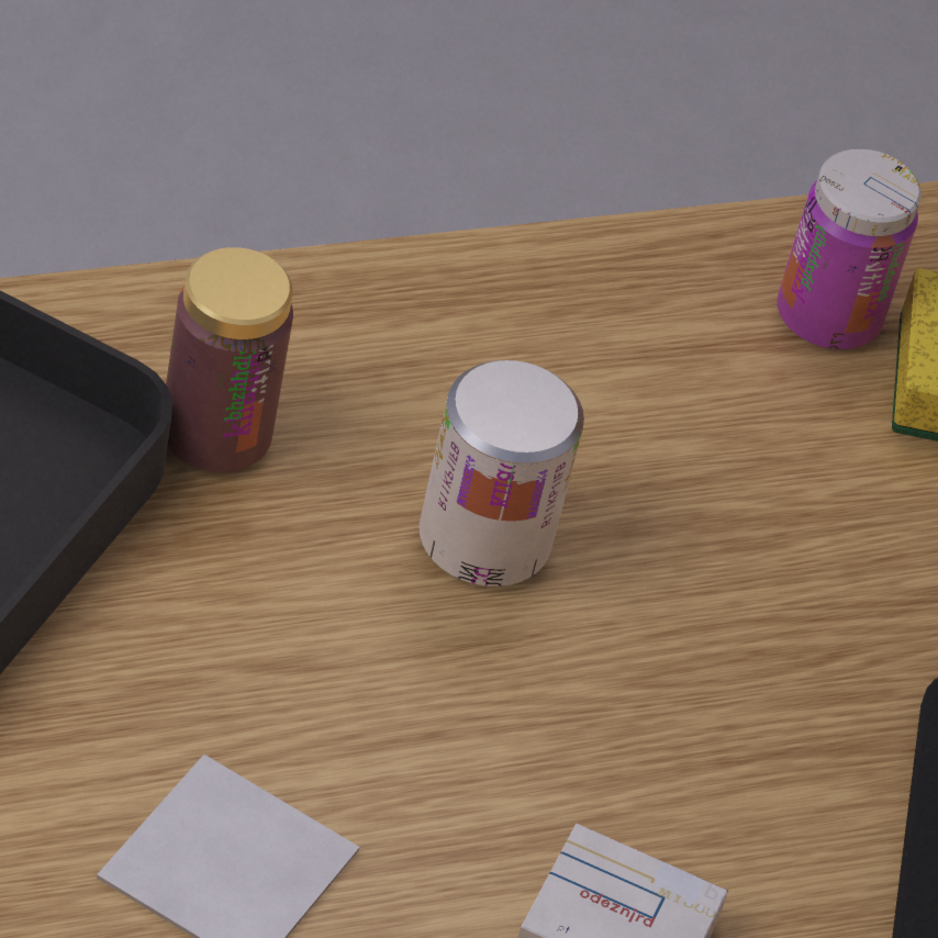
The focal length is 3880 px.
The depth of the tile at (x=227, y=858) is 1.96 m.
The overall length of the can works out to 0.13 m.
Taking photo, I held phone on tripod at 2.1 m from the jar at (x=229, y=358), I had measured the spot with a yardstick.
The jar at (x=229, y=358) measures 0.06 m across.
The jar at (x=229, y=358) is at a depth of 2.1 m.
